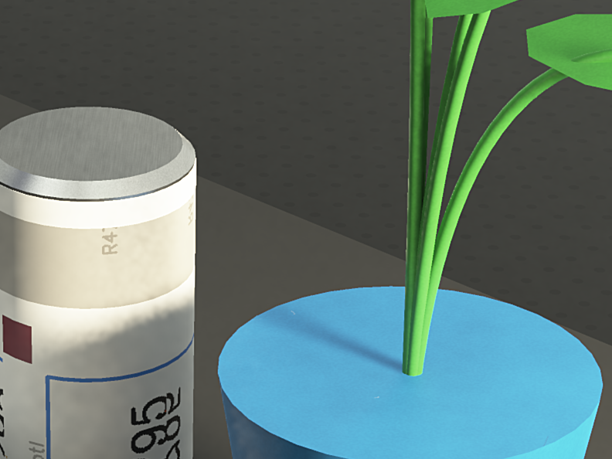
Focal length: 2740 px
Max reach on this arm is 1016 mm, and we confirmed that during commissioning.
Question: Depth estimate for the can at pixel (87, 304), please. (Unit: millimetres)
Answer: 822

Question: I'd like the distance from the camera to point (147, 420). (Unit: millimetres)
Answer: 846

